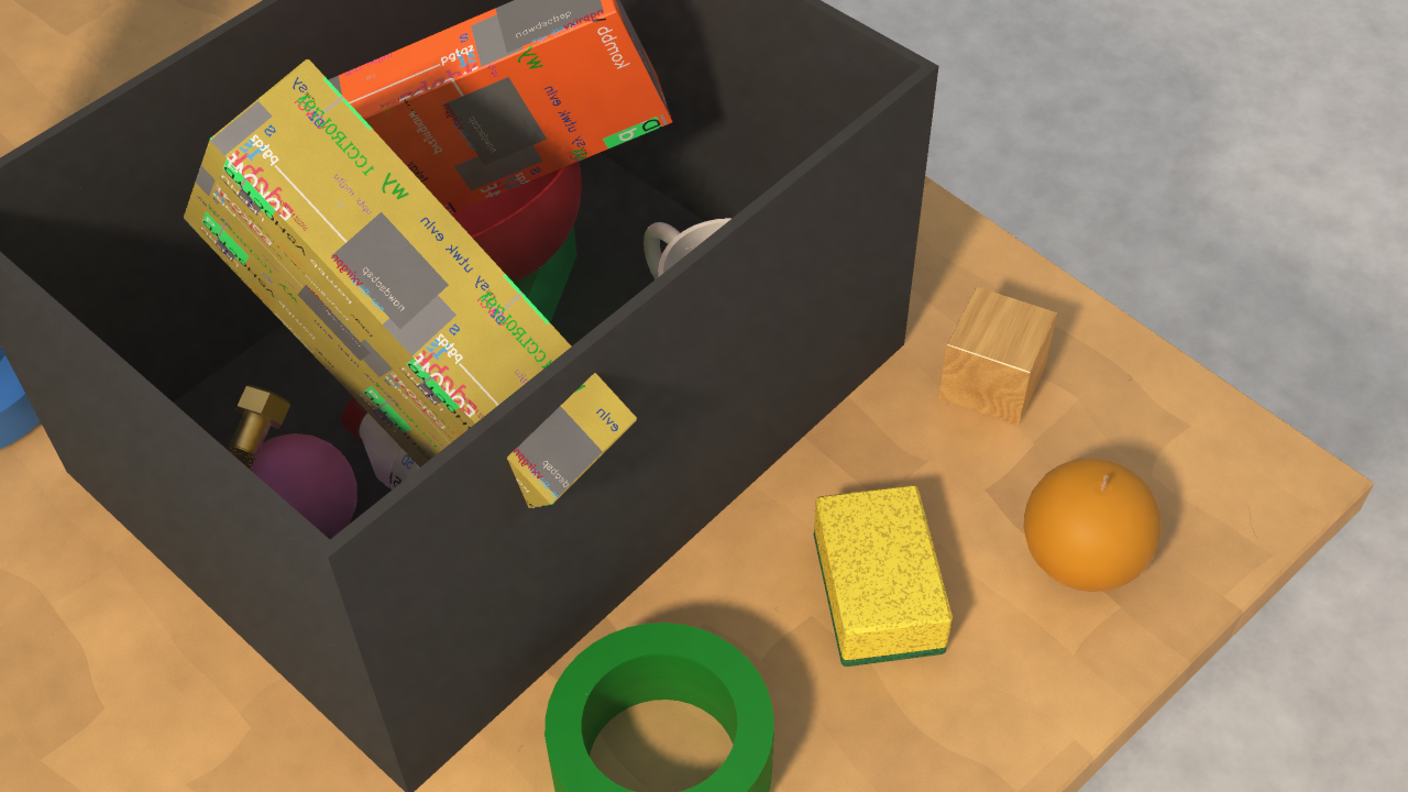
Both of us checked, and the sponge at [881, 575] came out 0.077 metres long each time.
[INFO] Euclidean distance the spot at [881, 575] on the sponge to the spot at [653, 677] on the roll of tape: 0.108 metres
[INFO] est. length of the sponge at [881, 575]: 0.077 metres
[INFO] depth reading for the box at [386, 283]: 0.61 metres
